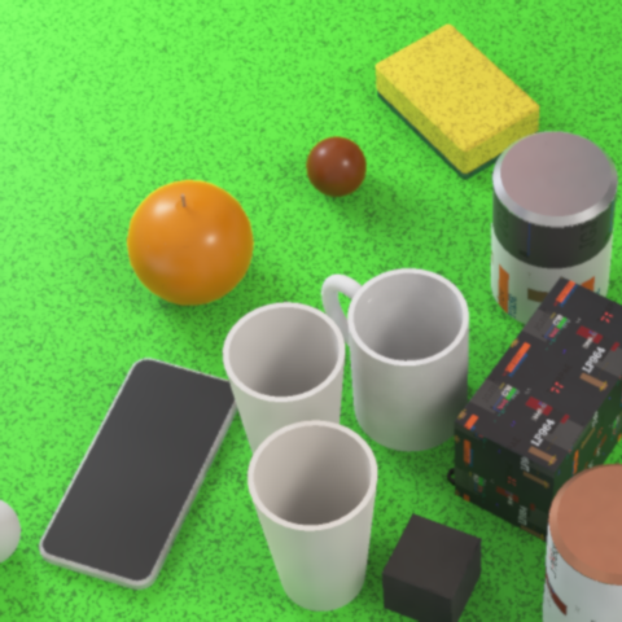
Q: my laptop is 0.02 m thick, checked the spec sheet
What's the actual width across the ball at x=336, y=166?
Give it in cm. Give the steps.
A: Distance from the camera ≈ 134.5 cm
Edges: (306, 166), (366, 166)
Apparent span = 366 - 306 = 60 px
Focal length ≈ 2080 px
Physical span = distance from the camera * apparent span / focal length = 134.5 * 60 / 2080 = 3.9 cm
